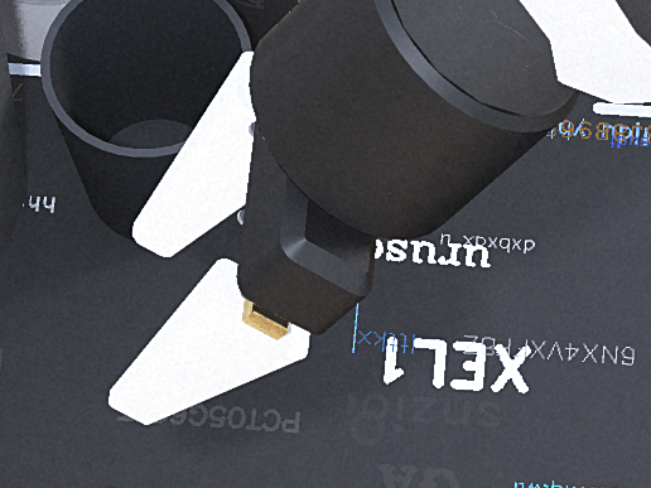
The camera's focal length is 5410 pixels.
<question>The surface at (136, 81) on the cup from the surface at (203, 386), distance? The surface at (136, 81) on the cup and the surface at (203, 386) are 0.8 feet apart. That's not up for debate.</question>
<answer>0.8 feet</answer>
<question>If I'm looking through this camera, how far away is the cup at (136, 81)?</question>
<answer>4.6 feet</answer>
